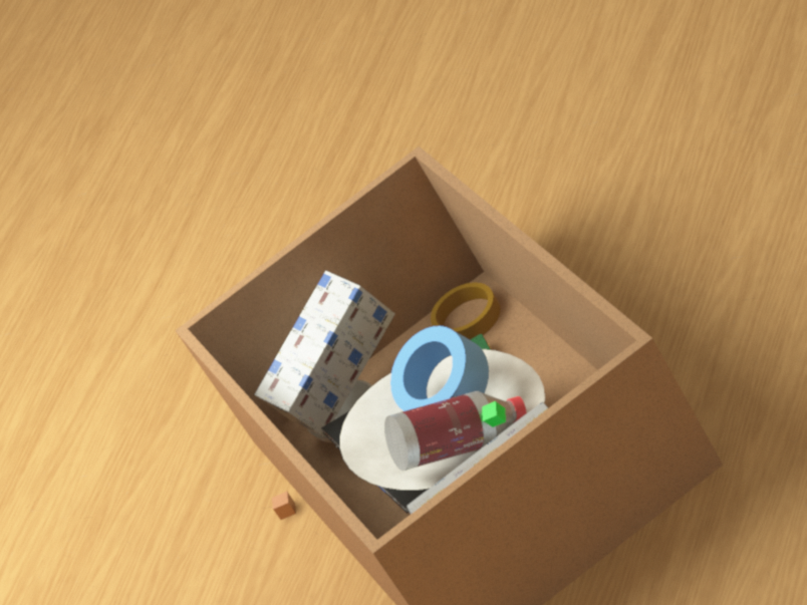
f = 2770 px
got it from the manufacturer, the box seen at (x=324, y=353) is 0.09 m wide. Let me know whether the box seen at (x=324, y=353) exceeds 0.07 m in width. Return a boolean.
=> True
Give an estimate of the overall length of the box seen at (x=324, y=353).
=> 0.16 m.
